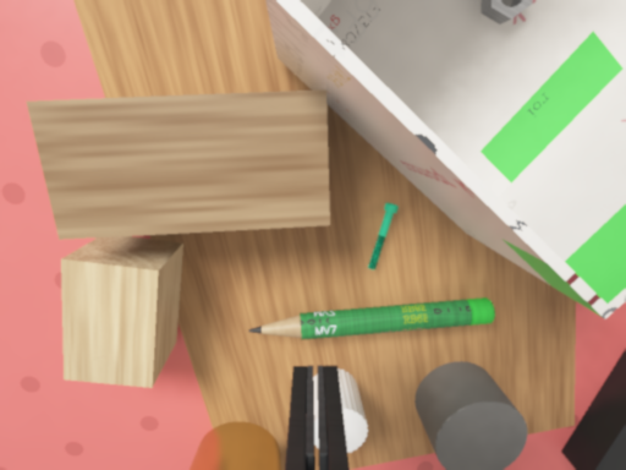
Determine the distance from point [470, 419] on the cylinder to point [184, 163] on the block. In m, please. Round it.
0.16
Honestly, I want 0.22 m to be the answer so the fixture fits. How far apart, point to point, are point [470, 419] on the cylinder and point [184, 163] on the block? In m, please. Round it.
0.16
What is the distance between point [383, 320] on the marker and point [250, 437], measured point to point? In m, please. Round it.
0.09
